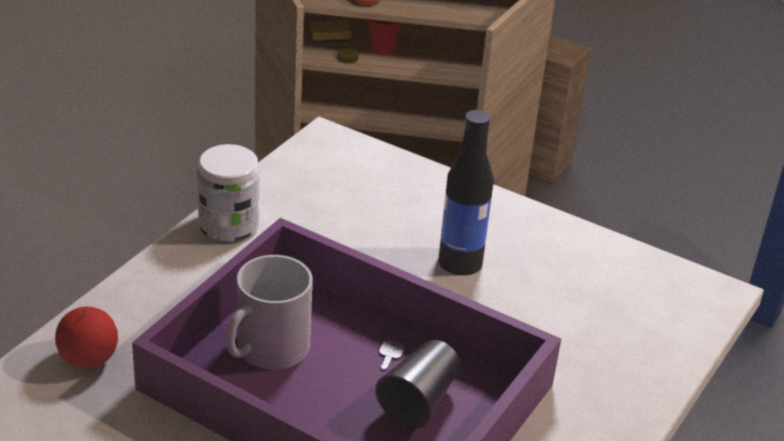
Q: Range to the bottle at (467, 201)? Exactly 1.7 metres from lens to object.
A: 1.7 metres
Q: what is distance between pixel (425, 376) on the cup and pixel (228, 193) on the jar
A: ~0.41 metres
